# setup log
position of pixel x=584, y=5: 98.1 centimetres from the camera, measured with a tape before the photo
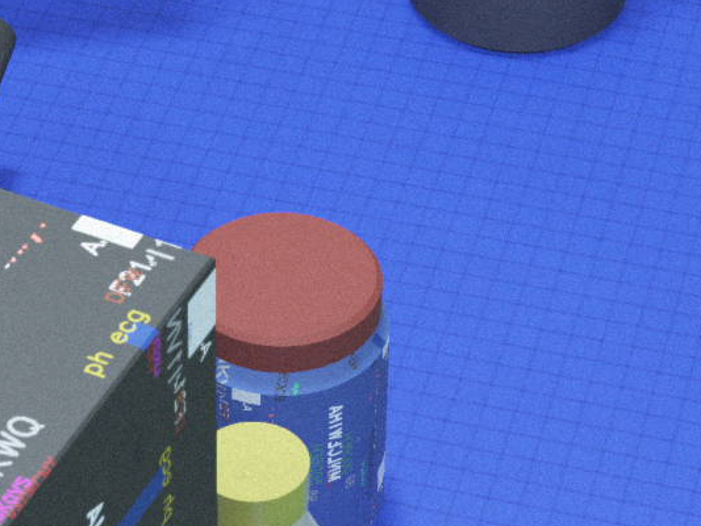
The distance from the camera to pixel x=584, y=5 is 98.1 centimetres.
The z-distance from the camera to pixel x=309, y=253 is 79.7 centimetres.
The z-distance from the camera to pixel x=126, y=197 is 93.4 centimetres.
